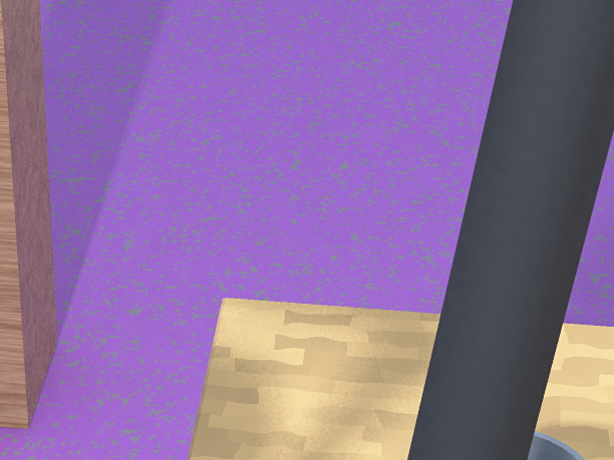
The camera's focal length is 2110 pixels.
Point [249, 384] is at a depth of 44.4 inches.
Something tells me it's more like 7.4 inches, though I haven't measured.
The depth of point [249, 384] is 44.4 inches.
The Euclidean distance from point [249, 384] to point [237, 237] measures 69.6 inches.
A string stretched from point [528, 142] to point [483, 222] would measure 1.3 inches.
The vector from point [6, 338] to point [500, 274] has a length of 72.5 inches.
